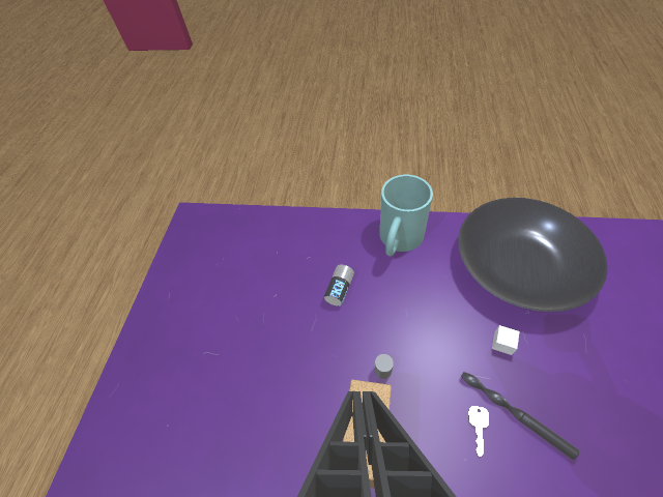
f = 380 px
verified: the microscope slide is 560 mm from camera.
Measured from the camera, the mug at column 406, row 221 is 493 mm away.
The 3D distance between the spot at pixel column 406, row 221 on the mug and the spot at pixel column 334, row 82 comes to 2221 mm.
